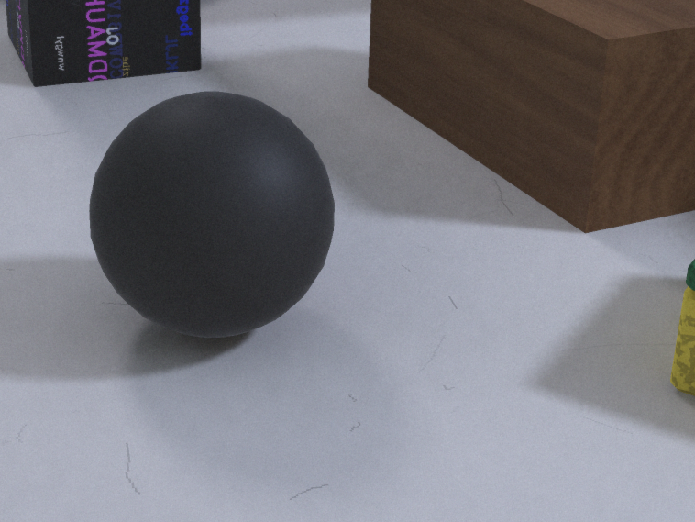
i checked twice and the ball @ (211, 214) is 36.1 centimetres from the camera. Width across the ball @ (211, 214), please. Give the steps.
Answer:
Depth ≈ 36.1 cm (your figure)
Endpoints: (106, 151), (315, 277)
Size in the image = √((315 - 106)² + (277 - 151)²) = 244 px
Focal length ≈ 1350 px
Actual size = depth · size in the image / focal length = 36.1 · 244 / 1350 = 6.5 cm
